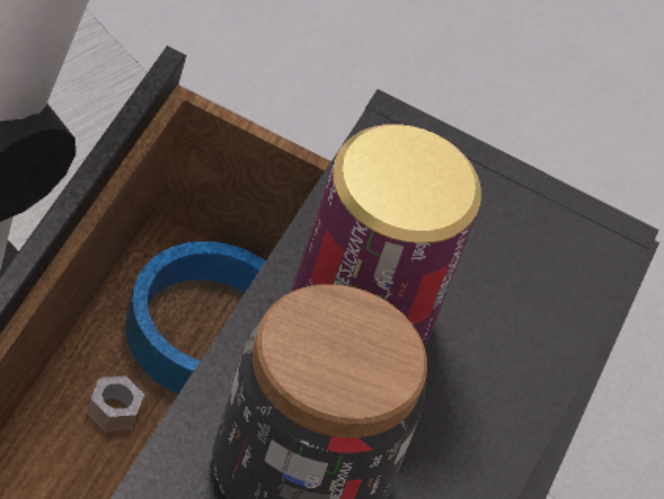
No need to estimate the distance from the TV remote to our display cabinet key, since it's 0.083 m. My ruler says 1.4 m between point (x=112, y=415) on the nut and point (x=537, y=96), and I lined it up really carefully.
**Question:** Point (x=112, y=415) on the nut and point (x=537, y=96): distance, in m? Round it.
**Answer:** 1.4 m

